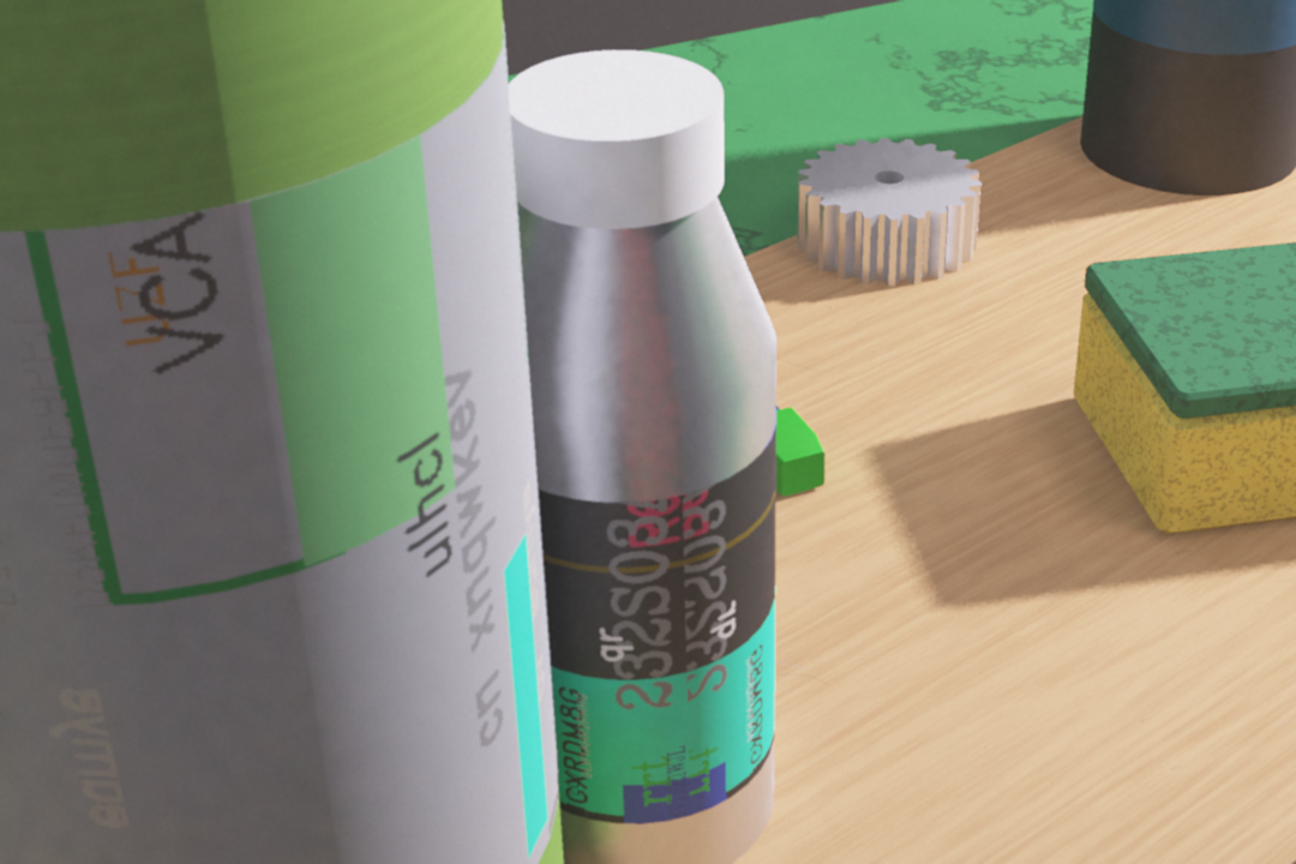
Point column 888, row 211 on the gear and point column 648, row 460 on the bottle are 8.7 inches apart.
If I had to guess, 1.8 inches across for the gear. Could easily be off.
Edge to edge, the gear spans 1.7 inches.
